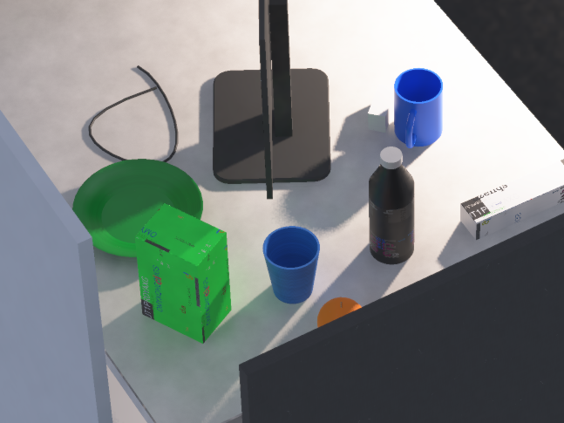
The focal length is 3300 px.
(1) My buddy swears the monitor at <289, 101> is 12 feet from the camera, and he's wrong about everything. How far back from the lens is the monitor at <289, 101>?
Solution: It's 15.5 feet away.
